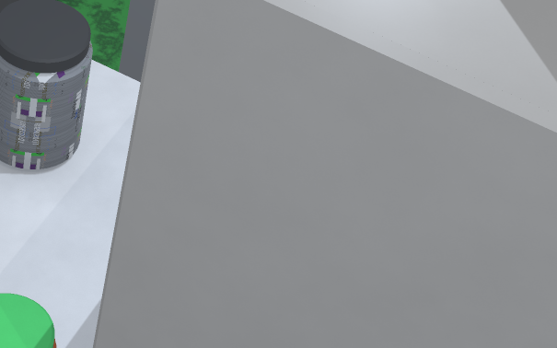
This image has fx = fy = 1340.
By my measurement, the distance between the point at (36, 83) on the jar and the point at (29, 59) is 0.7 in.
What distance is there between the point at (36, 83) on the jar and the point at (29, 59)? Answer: I get 0.7 in.
